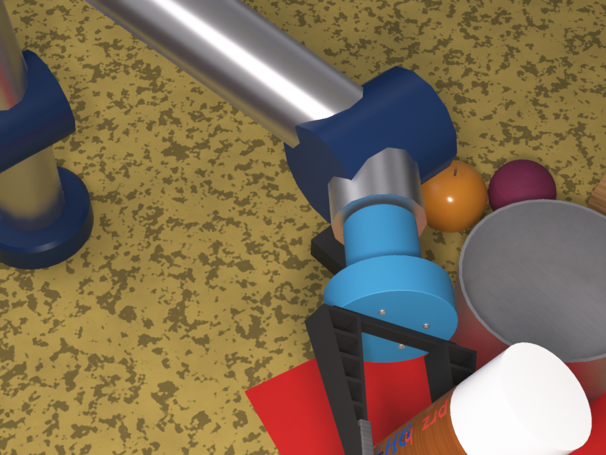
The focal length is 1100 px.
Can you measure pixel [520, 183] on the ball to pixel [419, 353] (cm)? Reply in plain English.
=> Looks like 38.2cm.
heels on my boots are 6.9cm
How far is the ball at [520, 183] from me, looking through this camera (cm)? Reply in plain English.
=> It's about 106cm away.
